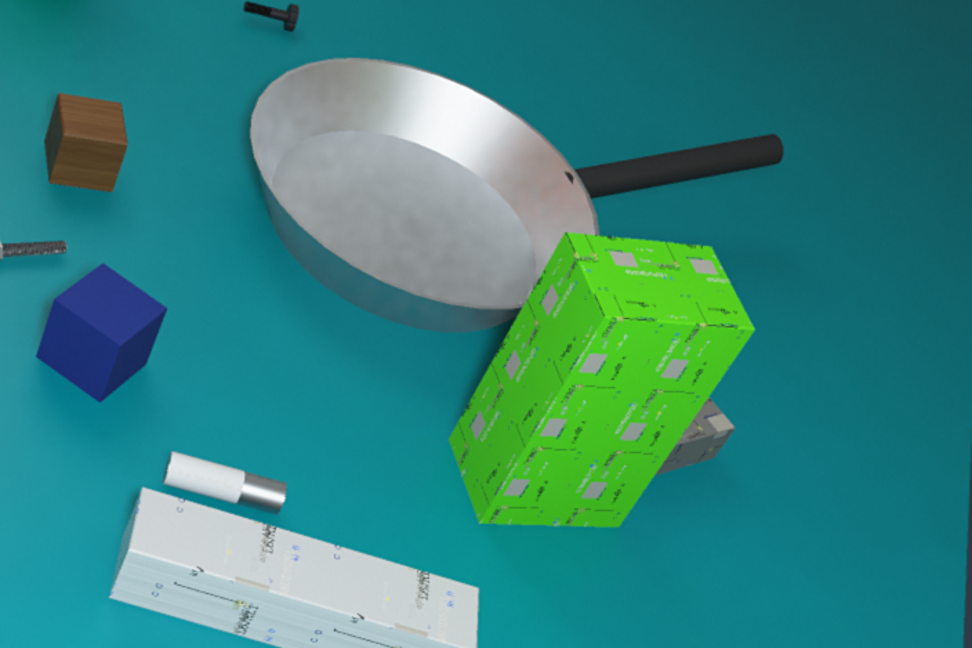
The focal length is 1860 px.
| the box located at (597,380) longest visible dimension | 18.4 centimeters |
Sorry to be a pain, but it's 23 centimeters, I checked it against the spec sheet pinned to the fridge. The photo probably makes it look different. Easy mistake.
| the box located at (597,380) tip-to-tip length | 23 centimeters |
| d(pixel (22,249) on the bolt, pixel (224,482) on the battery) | 24.8 centimeters |
